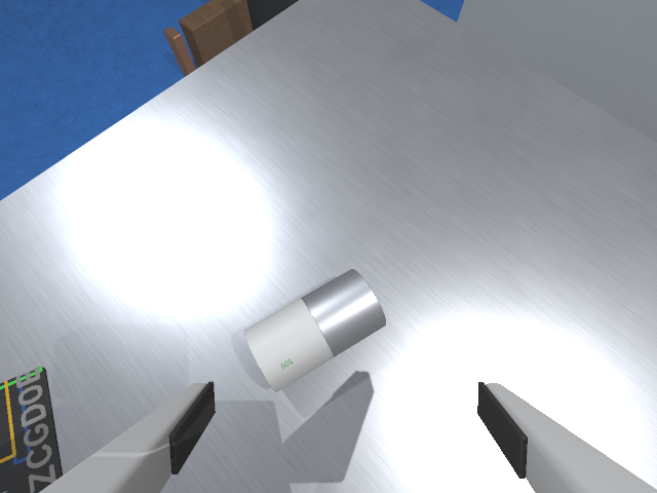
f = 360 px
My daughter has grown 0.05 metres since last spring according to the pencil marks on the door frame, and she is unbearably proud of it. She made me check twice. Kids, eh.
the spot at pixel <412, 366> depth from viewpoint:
0.18 metres
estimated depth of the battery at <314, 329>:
0.16 metres
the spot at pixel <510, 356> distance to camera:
0.19 metres
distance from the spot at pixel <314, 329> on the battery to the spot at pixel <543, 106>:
0.22 metres
